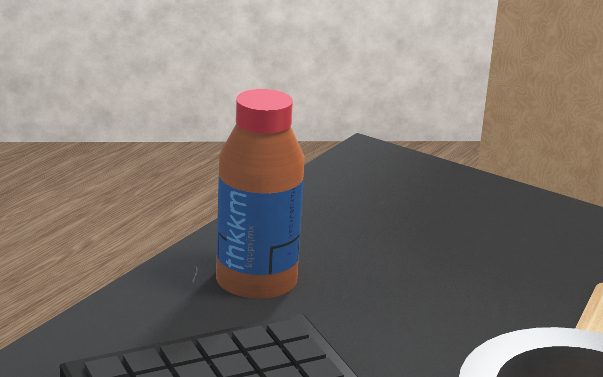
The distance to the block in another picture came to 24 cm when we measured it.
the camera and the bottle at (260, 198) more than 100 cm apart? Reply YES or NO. NO.
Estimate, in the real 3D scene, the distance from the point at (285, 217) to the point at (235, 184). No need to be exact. About 3 cm.
